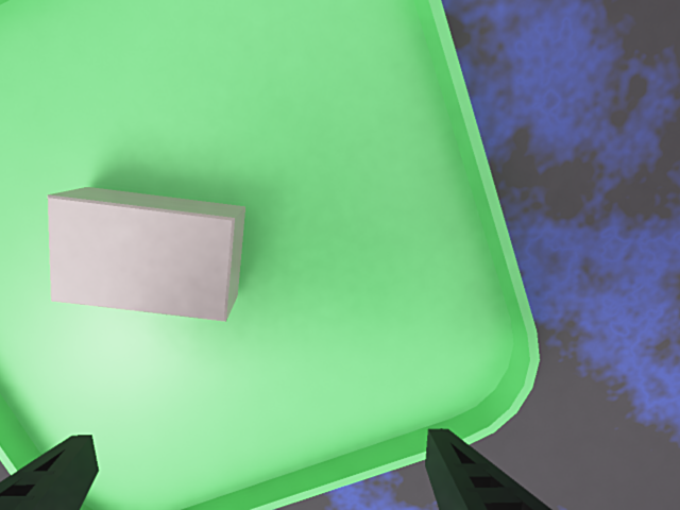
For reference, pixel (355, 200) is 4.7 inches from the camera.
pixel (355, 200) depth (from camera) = 4.7 inches
